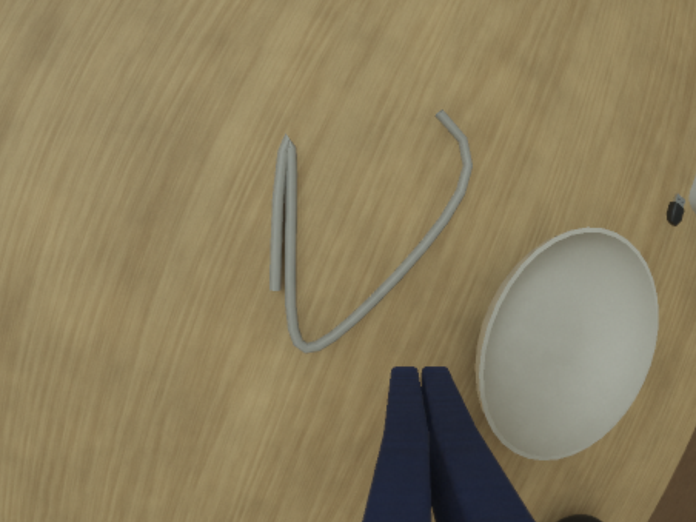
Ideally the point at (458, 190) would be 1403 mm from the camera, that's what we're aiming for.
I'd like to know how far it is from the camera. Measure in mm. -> 281 mm
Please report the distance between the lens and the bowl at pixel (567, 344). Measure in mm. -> 319 mm
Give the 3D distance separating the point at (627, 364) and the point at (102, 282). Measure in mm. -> 362 mm
